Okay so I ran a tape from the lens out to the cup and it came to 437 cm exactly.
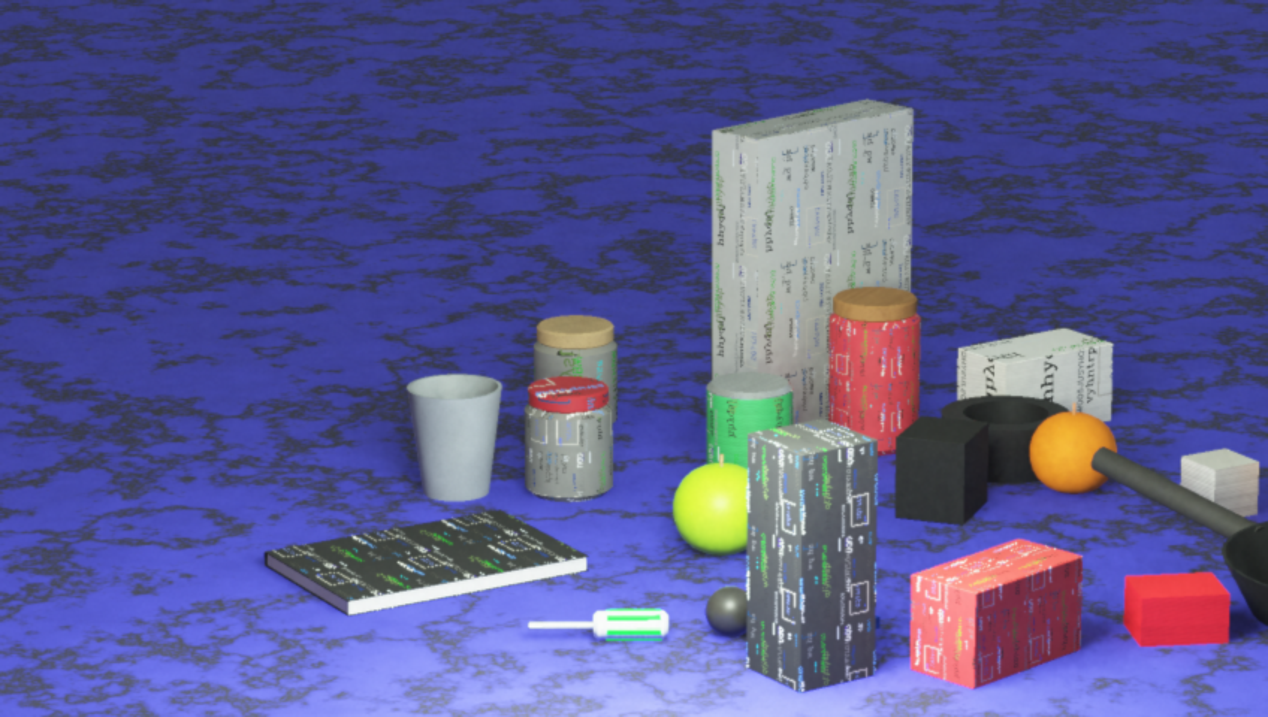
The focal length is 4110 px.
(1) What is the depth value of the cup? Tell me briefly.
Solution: 437 cm.
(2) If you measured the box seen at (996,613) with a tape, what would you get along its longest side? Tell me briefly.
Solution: 18 cm.
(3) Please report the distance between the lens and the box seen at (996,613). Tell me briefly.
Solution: It's 382 cm away.
